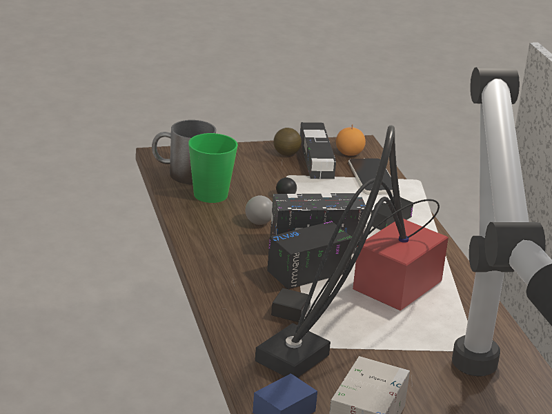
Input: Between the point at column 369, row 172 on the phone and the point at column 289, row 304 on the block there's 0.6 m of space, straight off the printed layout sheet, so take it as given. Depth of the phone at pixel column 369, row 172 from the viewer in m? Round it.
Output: 2.7
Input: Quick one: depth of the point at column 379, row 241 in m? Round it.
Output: 2.2
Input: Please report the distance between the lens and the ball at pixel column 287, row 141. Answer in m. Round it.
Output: 2.7
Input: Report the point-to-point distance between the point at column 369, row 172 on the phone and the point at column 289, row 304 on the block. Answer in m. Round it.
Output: 0.6
